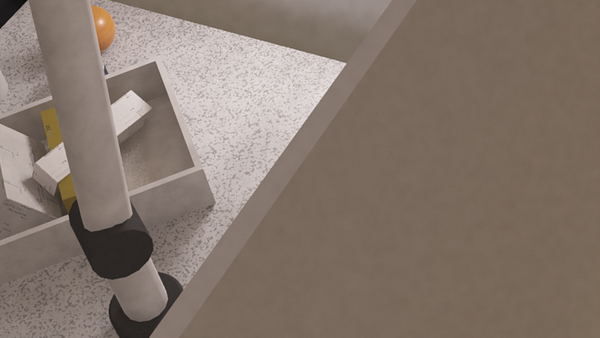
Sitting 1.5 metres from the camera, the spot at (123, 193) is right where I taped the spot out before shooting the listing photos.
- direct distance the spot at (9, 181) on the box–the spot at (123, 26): 0.5 metres
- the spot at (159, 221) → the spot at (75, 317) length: 0.2 metres
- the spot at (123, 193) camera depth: 1.5 metres
